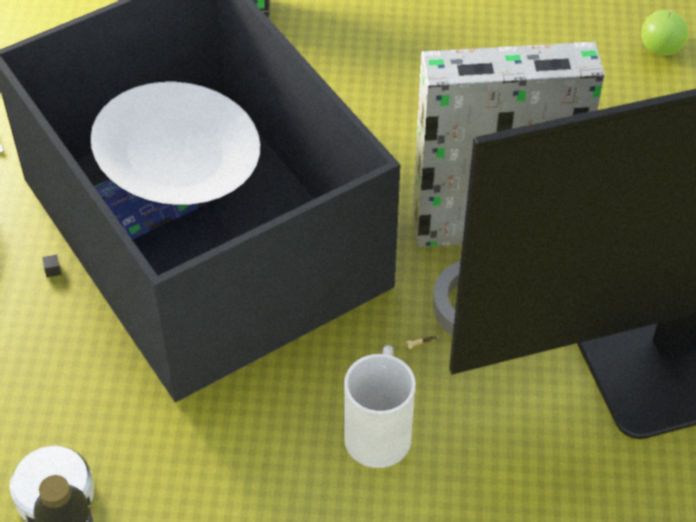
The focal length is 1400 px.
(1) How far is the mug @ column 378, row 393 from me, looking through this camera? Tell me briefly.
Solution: 1.54 metres from the camera.
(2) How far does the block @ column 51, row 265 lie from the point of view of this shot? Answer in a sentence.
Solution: Its depth is about 1.67 metres.
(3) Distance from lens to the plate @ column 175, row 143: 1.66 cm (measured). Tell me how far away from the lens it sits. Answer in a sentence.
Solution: It looks closer to 1.66 metres, so I'd double-check that 1.66 cm.
